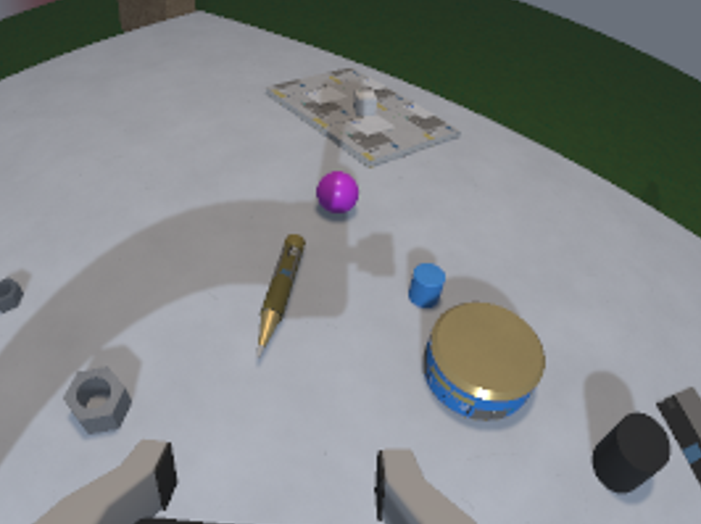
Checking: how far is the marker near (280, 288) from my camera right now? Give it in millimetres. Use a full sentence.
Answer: Measured from the camera, the marker near (280, 288) is 379 millimeters away.
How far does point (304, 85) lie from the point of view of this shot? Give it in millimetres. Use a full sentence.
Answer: Seen from the camera, point (304, 85) lies at a depth of 658 millimeters.
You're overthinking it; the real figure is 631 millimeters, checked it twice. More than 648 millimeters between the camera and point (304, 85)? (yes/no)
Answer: No.
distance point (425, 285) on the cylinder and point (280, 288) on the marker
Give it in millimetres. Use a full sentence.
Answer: Going straight from point (425, 285) on the cylinder to point (280, 288) on the marker covers 106 millimeters.
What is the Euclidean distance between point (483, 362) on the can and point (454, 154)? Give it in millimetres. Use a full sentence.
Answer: The straight-line distance between point (483, 362) on the can and point (454, 154) is 309 millimeters.
